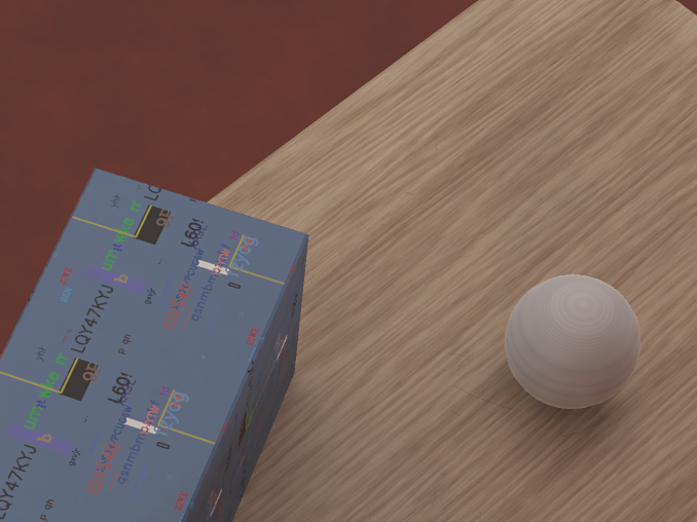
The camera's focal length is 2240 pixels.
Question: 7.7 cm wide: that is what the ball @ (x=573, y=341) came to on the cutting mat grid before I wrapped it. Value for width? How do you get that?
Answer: Real size ≈ 7.7 cm, as given
No estimate is needed, so the answer is 7.7 cm.
